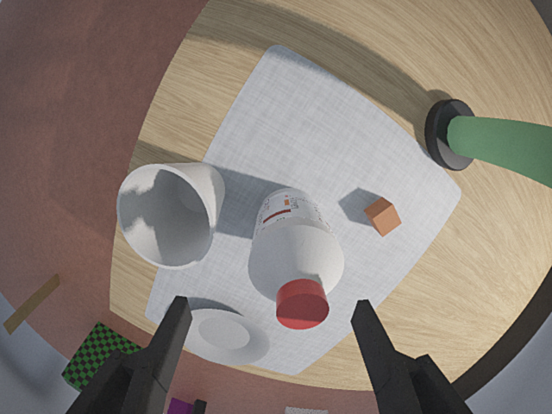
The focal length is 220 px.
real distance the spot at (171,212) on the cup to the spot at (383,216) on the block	222 mm
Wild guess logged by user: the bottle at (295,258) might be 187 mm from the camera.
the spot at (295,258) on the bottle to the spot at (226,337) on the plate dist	270 mm
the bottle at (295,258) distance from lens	131 mm
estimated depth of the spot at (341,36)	182 mm
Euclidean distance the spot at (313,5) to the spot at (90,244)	1756 mm
